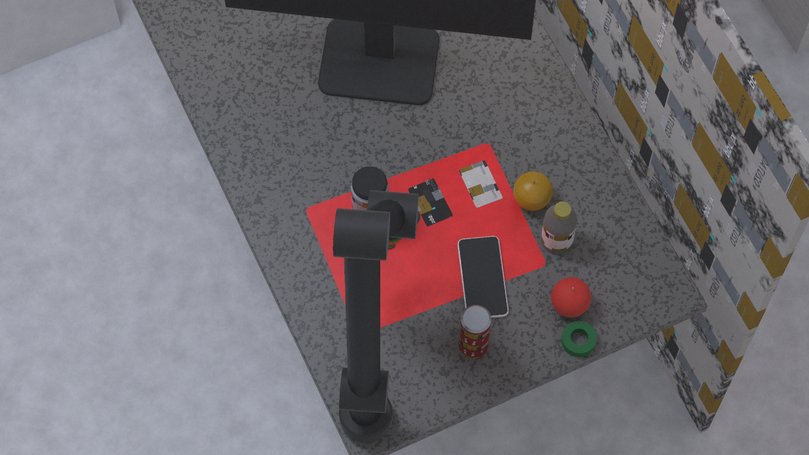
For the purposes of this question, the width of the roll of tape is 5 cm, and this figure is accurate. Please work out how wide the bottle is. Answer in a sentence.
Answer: The width of the bottle is 5 cm.
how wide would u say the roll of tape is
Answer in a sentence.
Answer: In reality, the roll of tape is 5 cm wide.
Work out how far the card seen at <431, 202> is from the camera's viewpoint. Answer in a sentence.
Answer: The depth at the card seen at <431, 202> is 269 cm.
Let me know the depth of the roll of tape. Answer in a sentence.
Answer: Relative to the camera, the roll of tape sits at a depth of 259 cm.
